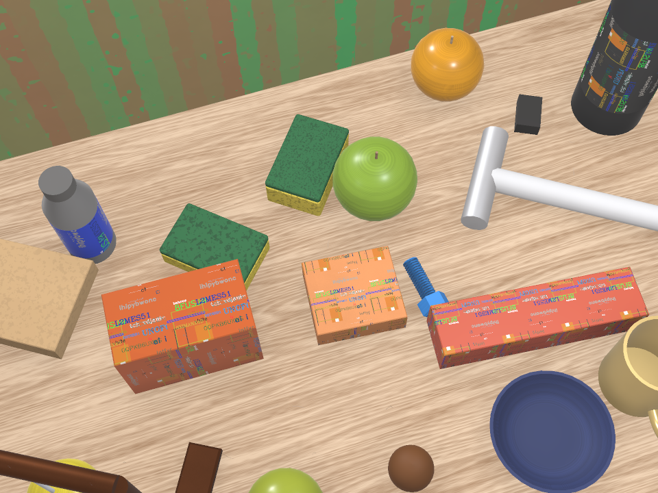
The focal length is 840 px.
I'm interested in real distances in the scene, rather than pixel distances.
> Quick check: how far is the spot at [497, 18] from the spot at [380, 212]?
24.4 inches.
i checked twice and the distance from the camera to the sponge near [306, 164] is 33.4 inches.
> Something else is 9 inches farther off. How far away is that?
42.4 inches.
